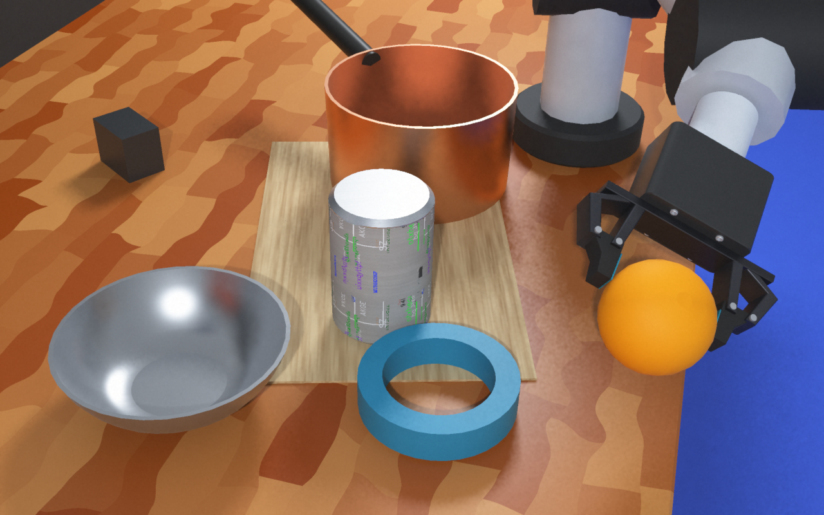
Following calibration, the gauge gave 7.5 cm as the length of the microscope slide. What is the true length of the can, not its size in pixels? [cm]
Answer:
~12 cm
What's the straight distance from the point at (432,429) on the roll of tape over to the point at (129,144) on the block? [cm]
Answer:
~42.9 cm
